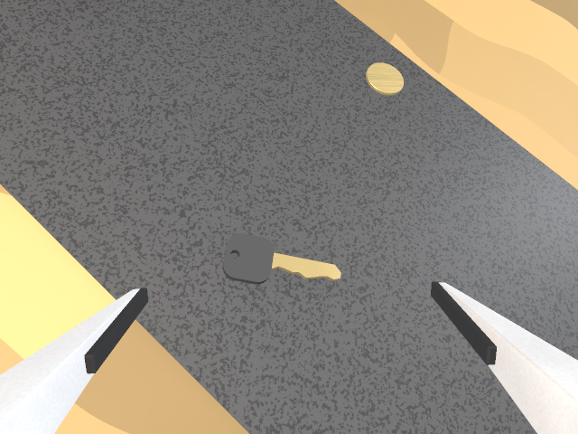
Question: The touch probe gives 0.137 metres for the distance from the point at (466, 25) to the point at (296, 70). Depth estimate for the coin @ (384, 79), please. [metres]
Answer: 0.25 metres

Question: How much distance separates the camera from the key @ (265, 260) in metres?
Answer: 0.186 metres

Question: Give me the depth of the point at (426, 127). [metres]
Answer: 0.244 metres

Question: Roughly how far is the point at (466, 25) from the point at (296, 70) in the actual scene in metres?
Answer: 0.137 metres

